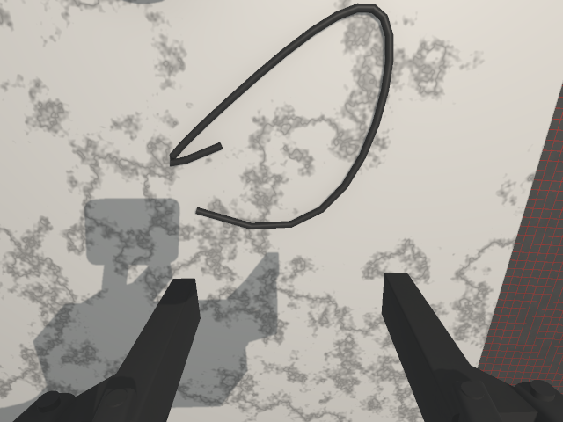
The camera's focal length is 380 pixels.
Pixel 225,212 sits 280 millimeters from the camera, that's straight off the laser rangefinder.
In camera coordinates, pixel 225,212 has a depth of 280 millimeters.
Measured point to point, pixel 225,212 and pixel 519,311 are 1242 millimeters apart.
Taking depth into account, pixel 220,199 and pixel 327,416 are 226 millimeters apart.
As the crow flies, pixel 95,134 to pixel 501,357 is 1410 millimeters.
